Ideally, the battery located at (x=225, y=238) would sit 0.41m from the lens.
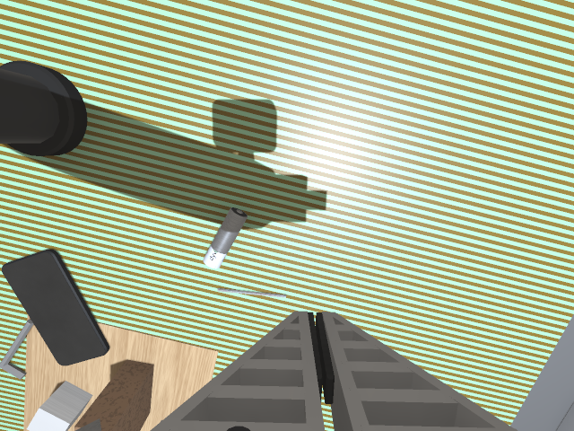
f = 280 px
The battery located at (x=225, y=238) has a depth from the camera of 0.306m.
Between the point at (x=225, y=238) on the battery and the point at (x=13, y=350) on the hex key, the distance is 0.329m.
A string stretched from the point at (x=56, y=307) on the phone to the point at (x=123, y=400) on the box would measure 0.14m.
